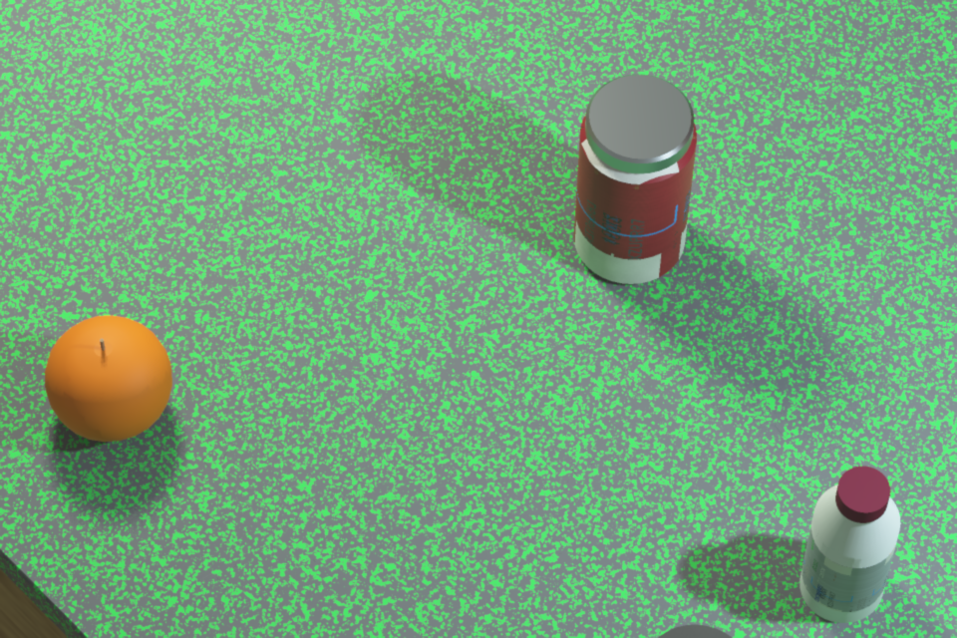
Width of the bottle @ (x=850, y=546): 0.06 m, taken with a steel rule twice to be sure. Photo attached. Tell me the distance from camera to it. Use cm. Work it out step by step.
Actual size ≈ 6.0 cm (given)
Opposite edges: (809, 533), (892, 554)
Size in pixels = √((892 - 809)² + (554 - 533)²) = 86 px
Focal length ≈ 3210 px
Depth = focal length × actual size / size in pixels = 3210 × 6.0 / 86 = 224.0 cm
